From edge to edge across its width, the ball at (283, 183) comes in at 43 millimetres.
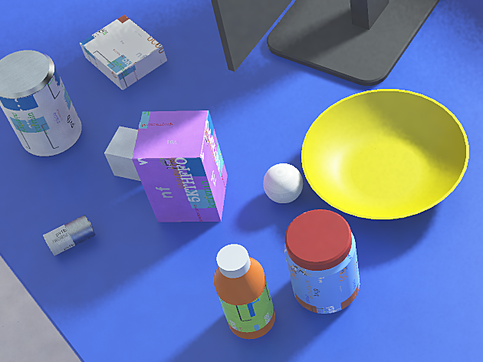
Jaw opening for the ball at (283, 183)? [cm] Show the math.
Real size = 4.3 cm (given)
No estimate is needed, so the answer is 4.3 cm.
